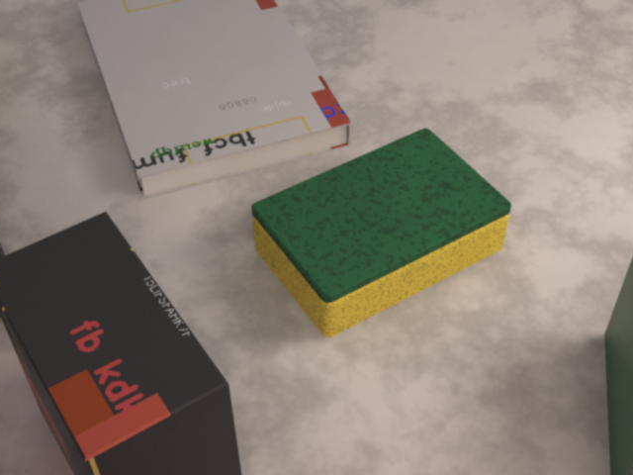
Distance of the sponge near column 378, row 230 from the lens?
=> 42.2 centimetres
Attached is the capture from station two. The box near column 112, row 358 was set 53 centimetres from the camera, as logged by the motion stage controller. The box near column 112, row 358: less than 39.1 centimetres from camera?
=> no
